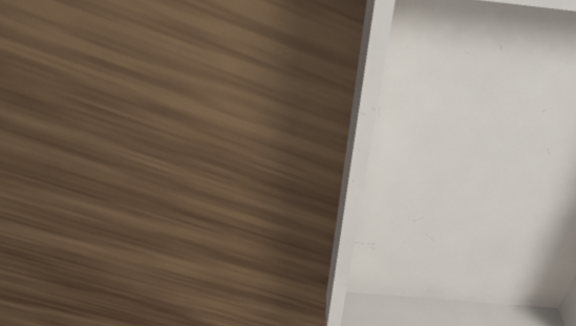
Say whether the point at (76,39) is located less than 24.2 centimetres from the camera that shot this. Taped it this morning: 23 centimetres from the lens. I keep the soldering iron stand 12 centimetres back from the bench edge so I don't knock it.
Yes.
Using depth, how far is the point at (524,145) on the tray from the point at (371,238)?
8.8 centimetres.
